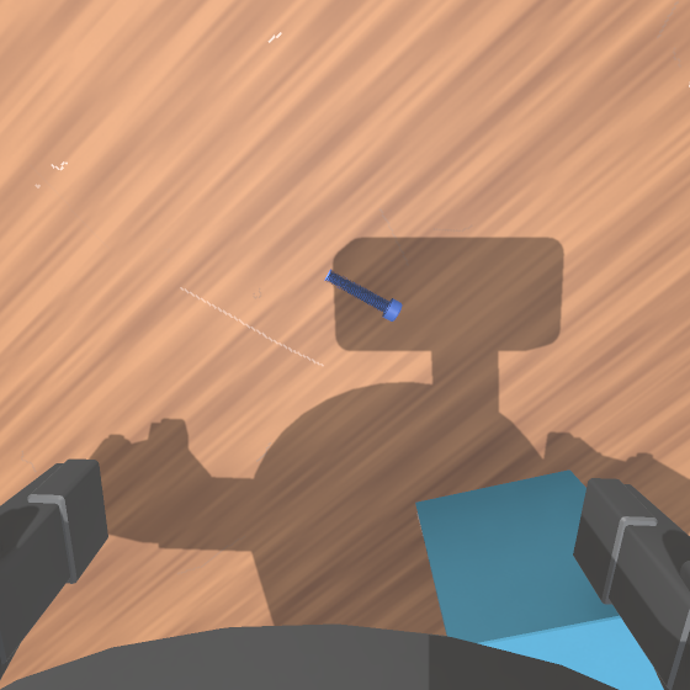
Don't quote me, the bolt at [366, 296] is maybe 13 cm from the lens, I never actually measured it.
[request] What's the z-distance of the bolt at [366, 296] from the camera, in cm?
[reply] 14
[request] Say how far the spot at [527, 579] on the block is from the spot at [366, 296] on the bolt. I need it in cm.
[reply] 8
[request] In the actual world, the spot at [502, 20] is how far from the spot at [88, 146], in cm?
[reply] 12
